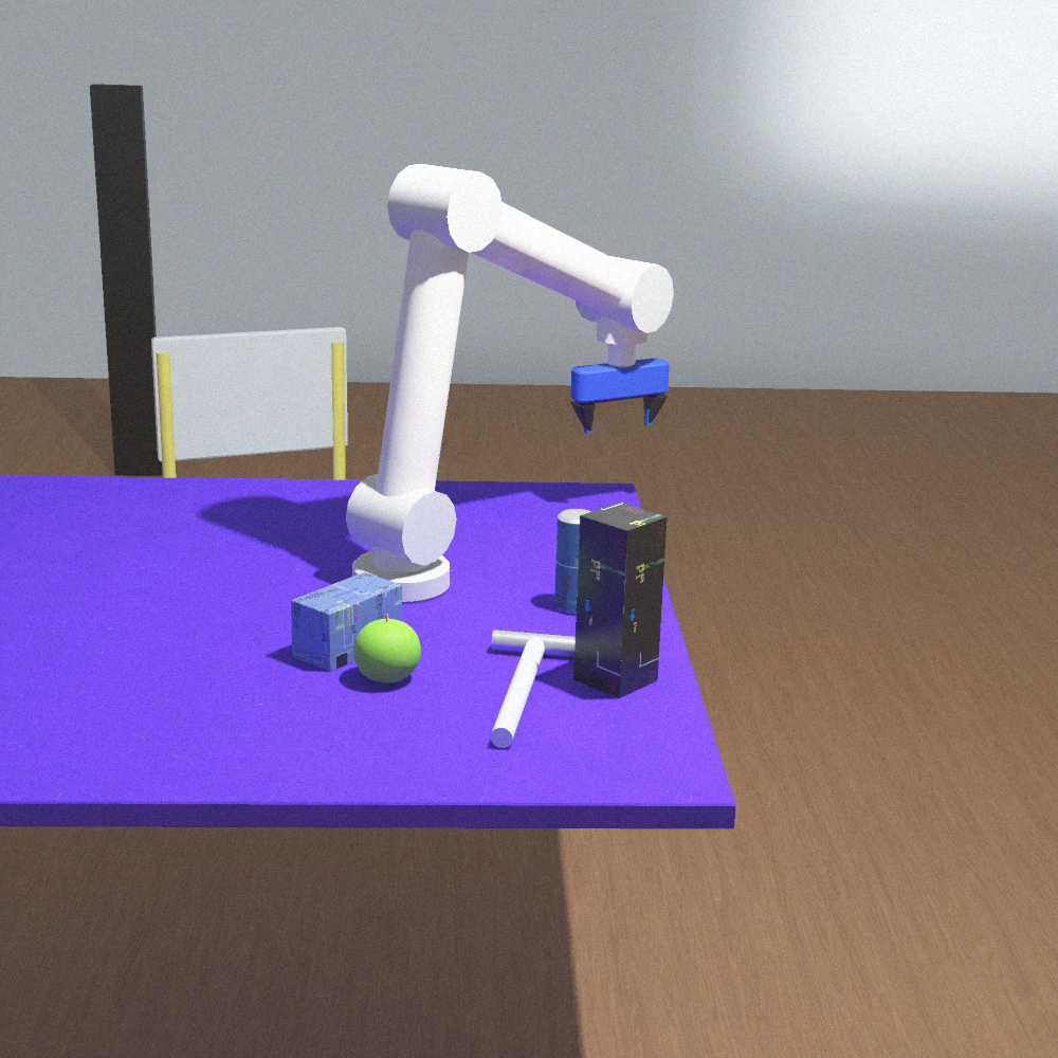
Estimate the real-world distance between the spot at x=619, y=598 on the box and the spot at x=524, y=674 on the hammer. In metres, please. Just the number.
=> 0.15
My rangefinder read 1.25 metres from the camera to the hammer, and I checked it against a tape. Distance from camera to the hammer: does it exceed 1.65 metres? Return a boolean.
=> false
